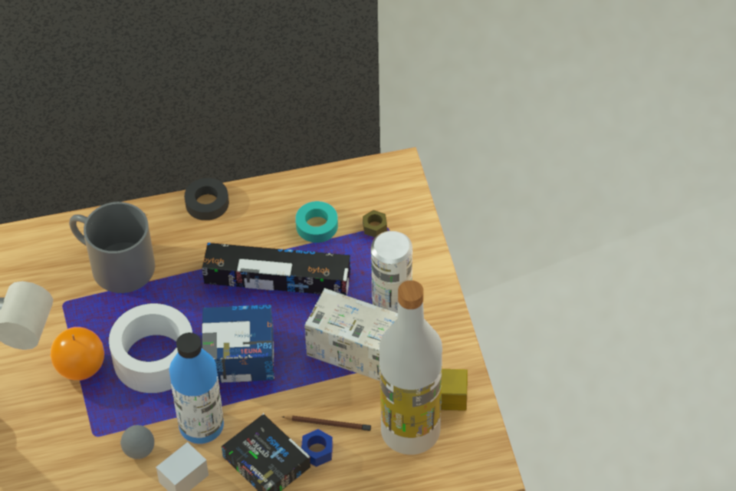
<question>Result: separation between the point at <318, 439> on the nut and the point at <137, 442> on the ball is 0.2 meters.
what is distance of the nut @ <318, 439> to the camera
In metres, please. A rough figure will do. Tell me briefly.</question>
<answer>It's 2.2 meters away.</answer>
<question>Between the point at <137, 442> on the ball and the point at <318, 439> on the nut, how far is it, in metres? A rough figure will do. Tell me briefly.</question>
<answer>Based on your figure, 0.2 meters.</answer>
